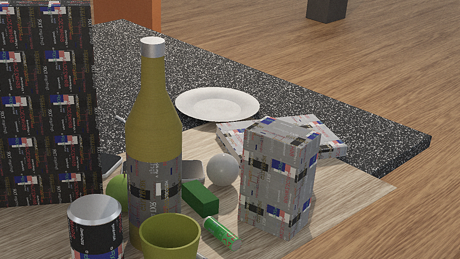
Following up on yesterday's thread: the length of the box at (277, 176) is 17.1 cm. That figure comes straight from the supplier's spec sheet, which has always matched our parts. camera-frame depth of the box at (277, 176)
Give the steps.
True size ~ 17.1 cm, as given
Edges: (267, 232), (284, 121)
Apparent size = sqrt((284 - 267)**2 + (232 - 121)**2) = 112 px
Focal length ~ 580 px
Depth = focal length * true size / apparent size = 580 * 17.1 / 112 = 88.6 cm
